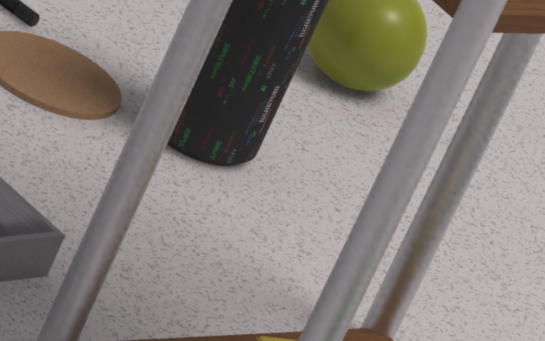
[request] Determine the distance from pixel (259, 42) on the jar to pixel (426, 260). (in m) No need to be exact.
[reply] 0.2 m.
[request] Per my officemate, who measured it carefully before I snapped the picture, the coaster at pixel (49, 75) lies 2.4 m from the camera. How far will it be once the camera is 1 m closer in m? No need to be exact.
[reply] 1.4 m.
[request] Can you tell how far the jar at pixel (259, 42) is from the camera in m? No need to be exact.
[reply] 2.4 m.
